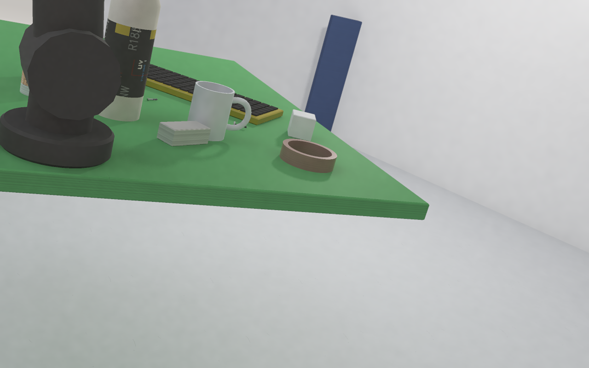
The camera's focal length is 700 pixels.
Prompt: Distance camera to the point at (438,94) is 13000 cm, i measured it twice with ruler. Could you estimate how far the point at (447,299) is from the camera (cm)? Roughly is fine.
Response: 267 cm.

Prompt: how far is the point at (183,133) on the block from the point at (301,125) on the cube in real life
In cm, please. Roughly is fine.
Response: 29 cm.

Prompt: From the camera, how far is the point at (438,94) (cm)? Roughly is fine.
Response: Roughly 407 cm. The 13000 cm figure must have the wrong number or unit.

